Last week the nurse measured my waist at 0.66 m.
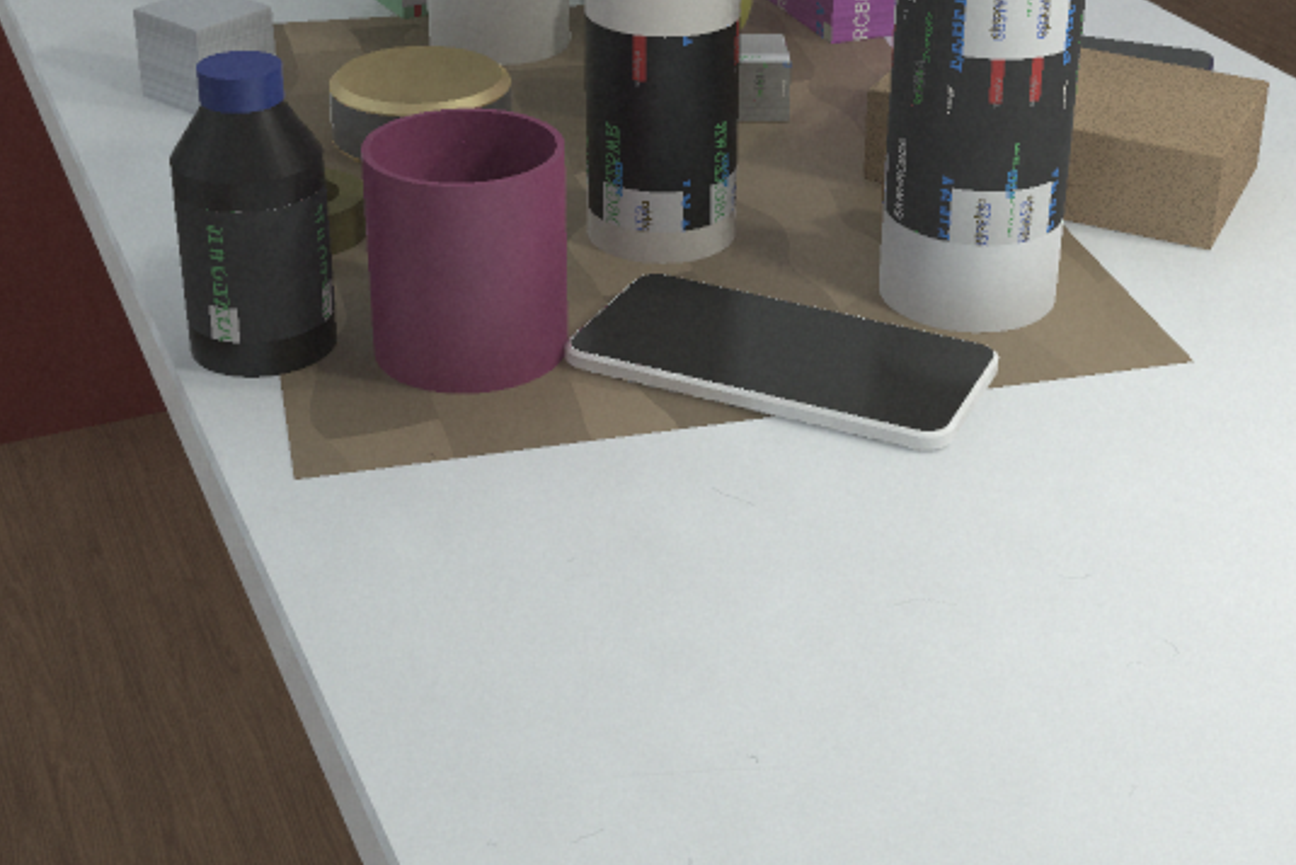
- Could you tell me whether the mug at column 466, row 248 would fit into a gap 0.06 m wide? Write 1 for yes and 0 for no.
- 0
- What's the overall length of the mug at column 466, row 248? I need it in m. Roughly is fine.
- 0.11 m.
